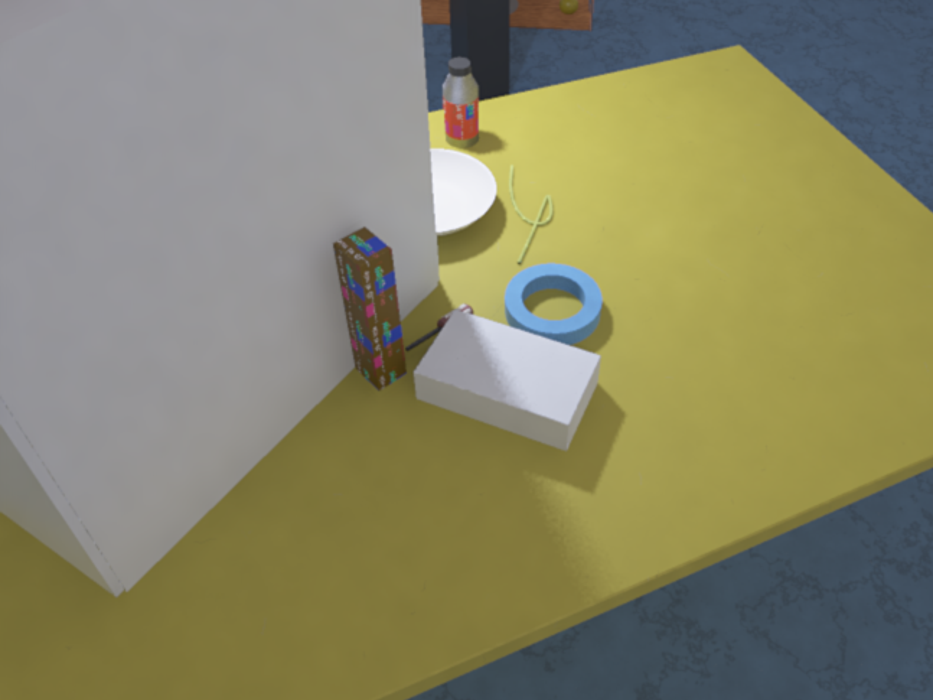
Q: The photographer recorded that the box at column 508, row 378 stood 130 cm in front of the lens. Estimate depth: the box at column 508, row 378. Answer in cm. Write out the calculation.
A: Distance ~ 130.0 cm, as given
There's nothing to calculate: the depth is 130.0 cm.
